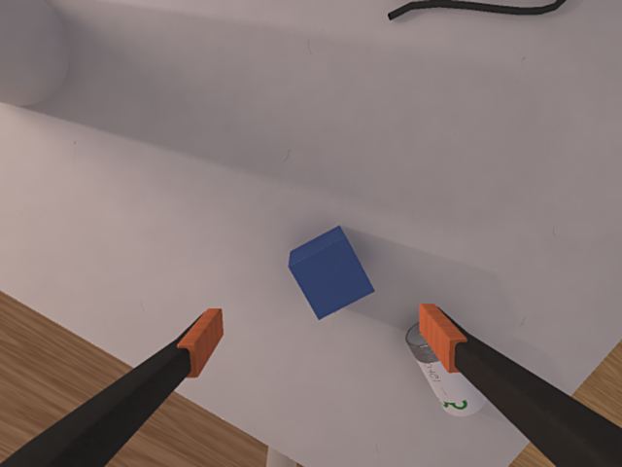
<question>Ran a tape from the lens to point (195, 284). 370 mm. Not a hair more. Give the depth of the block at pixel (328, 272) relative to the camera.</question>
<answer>Depth: 314 mm.</answer>
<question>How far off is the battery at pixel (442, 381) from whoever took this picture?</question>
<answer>349 mm.</answer>
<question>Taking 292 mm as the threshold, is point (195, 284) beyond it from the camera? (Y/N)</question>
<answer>Y</answer>
